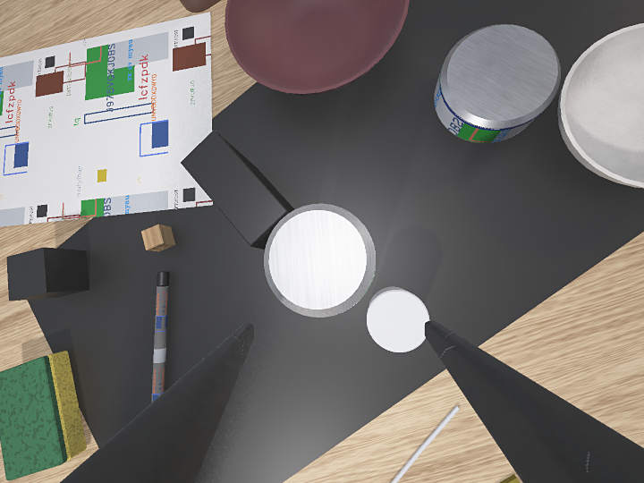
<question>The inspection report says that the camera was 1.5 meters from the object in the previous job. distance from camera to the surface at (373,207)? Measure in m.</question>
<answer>~0.269 meters.</answer>
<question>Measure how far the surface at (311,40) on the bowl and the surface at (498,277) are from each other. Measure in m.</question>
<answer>~0.276 meters.</answer>
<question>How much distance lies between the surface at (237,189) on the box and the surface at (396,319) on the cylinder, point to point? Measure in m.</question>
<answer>~0.141 meters.</answer>
